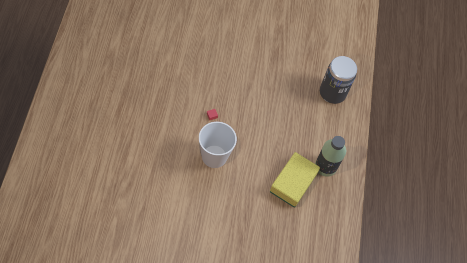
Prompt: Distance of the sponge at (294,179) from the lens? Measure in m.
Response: It's about 1.62 meters away.

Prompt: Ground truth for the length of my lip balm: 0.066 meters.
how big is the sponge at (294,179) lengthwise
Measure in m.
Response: 0.12 meters, roughly.

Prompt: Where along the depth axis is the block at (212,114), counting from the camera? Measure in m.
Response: The depth is 1.71 meters.

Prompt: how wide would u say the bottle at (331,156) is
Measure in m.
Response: About 0.05 meters.

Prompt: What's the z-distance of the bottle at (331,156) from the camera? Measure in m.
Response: About 1.59 meters.

